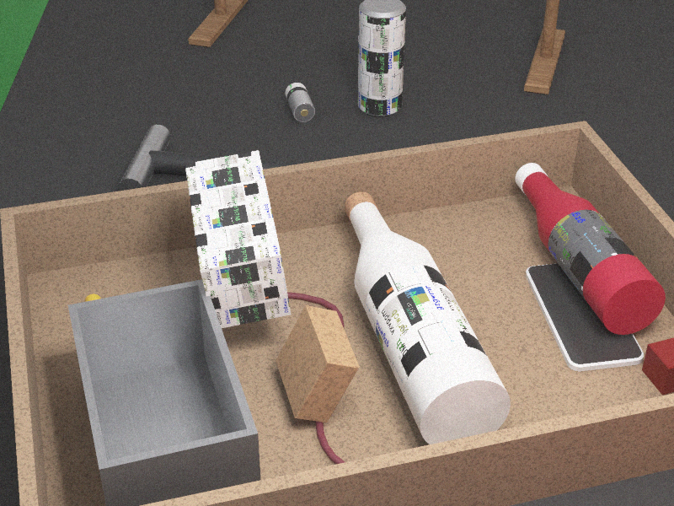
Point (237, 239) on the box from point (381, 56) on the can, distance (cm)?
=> Approx. 43.1 cm.
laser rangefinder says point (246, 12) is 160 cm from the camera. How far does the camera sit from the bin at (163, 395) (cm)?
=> Approx. 98.4 cm.
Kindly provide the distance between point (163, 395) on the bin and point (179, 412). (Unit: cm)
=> Approx. 2.7 cm.
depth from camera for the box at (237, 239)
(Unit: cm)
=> Approx. 95.5 cm.
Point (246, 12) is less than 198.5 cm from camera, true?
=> Yes.
